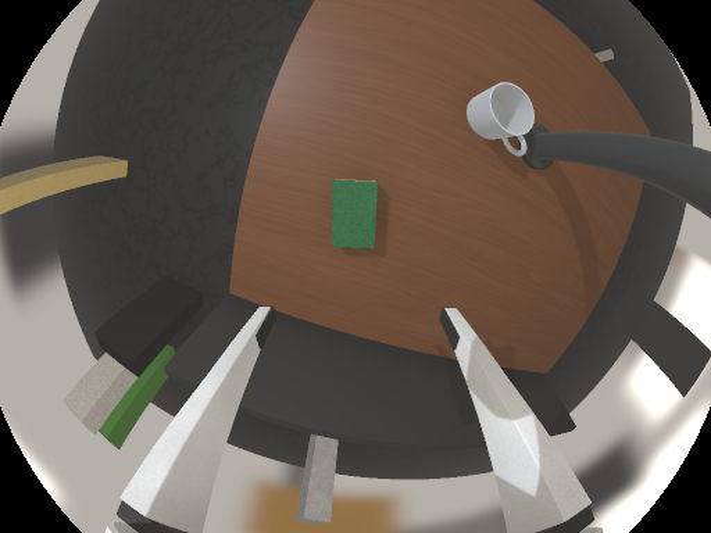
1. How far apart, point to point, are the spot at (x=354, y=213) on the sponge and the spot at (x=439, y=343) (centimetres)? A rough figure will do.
36 cm
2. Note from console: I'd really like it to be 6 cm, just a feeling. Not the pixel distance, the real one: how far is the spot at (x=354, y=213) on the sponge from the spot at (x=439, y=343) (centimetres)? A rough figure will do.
36 cm
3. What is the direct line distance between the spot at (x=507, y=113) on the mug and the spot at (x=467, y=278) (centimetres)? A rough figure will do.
33 cm
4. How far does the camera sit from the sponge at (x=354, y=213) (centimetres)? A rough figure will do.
36 cm
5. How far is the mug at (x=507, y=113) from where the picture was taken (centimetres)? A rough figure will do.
30 cm
